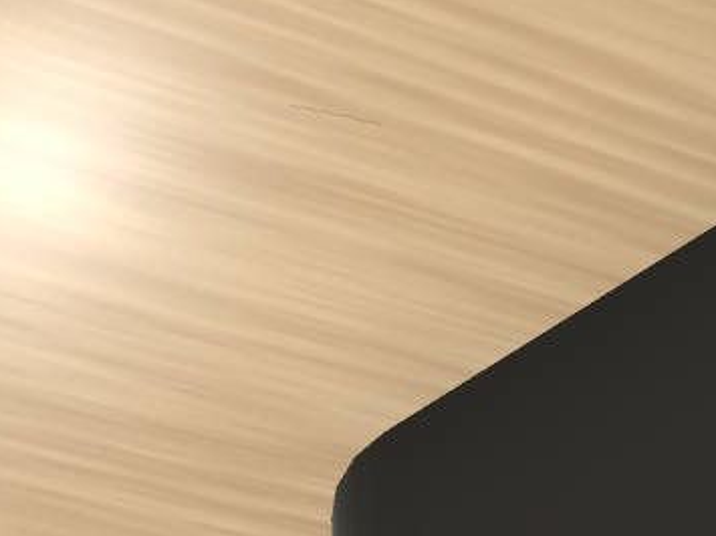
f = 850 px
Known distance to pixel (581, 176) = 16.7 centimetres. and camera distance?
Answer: 16.7 centimetres
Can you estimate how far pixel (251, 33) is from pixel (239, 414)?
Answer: 8.5 centimetres
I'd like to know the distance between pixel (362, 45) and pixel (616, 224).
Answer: 6.2 centimetres
